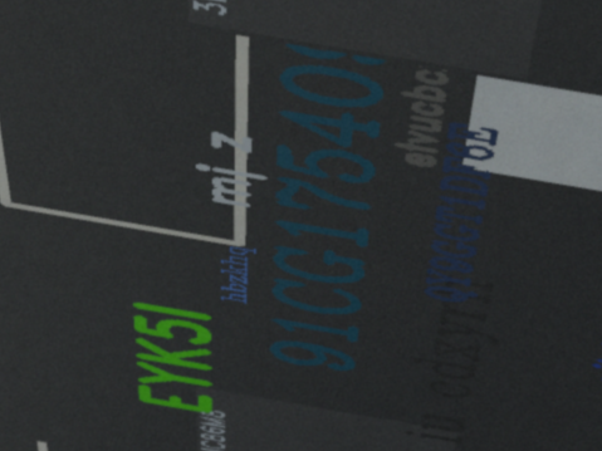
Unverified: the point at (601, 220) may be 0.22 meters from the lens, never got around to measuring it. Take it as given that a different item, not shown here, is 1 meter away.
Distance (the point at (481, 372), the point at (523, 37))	0.07 meters.
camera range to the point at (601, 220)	0.27 meters.
